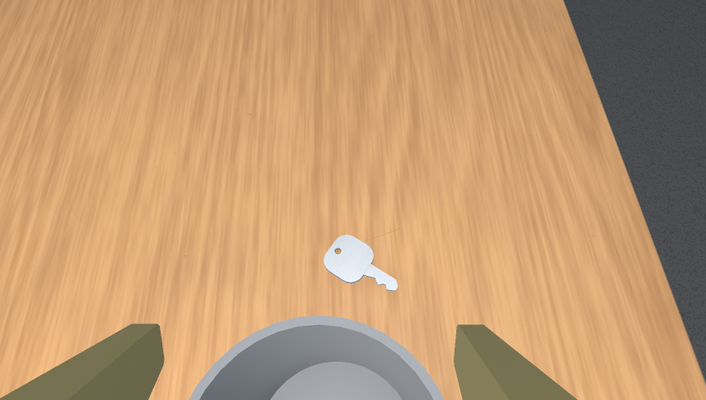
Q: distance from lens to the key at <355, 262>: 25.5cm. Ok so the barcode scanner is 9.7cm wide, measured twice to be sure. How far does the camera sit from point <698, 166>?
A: around 109cm
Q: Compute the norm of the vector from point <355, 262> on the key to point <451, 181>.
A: around 8.2cm
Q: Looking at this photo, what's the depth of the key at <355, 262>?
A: 25.5cm
